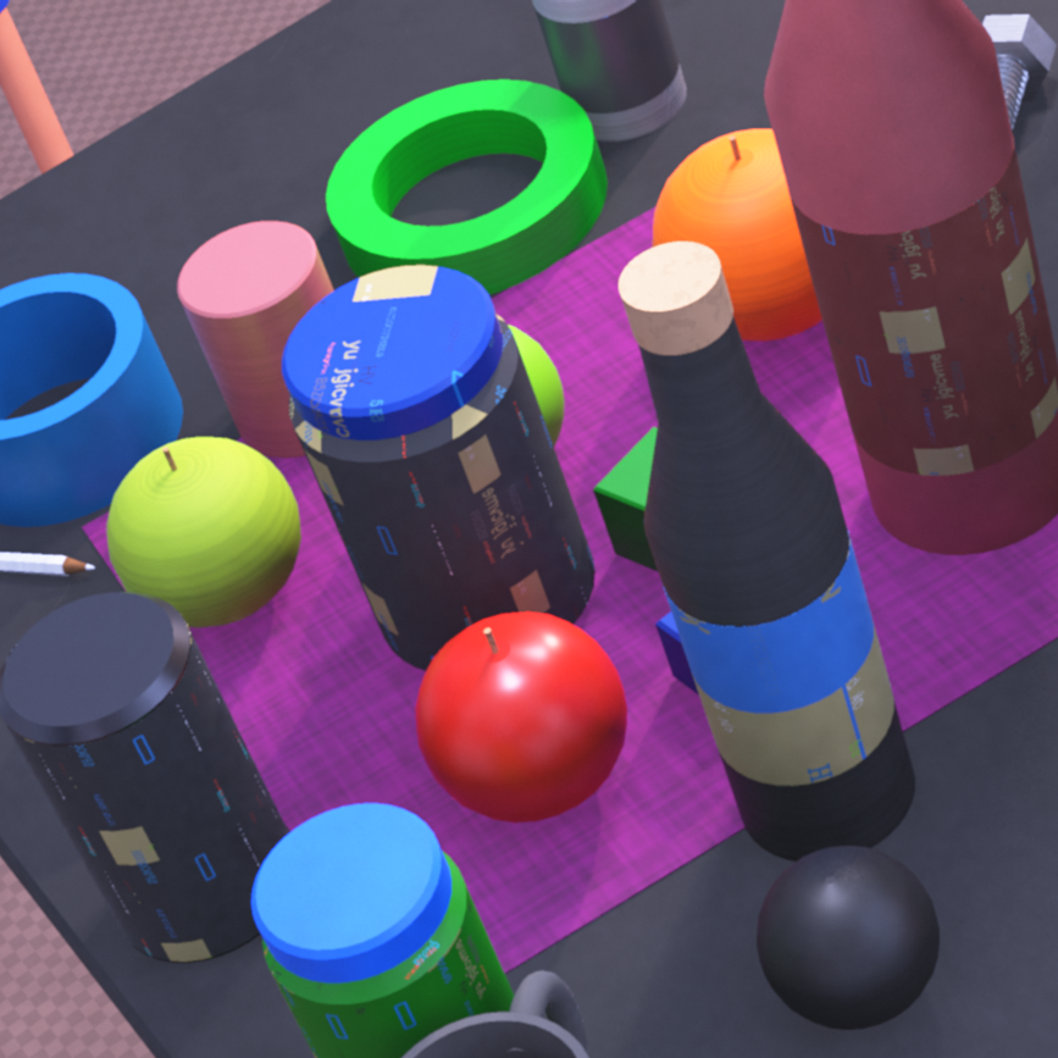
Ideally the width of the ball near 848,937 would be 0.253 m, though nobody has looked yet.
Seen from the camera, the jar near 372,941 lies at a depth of 0.912 m.
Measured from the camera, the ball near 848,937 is 0.967 m away.
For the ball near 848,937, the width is 0.056 m.
